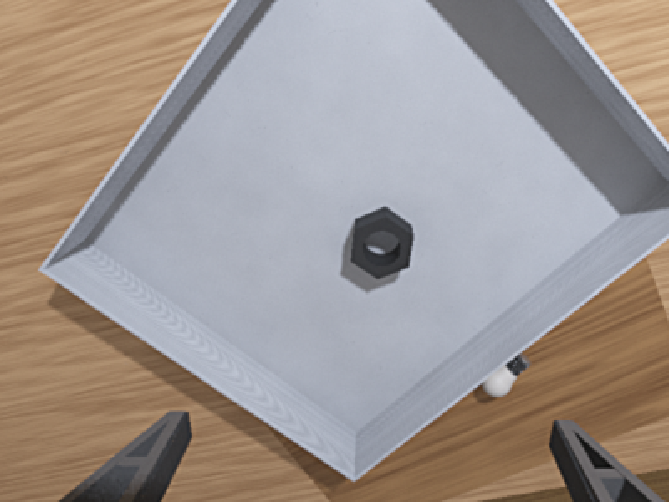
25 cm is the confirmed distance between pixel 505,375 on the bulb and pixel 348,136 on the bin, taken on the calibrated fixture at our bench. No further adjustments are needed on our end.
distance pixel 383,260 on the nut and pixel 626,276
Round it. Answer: ~21 cm.
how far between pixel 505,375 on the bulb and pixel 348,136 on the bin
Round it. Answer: 25 cm.
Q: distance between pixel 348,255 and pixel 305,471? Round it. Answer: ~26 cm.
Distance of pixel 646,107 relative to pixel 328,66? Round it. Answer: ~24 cm.
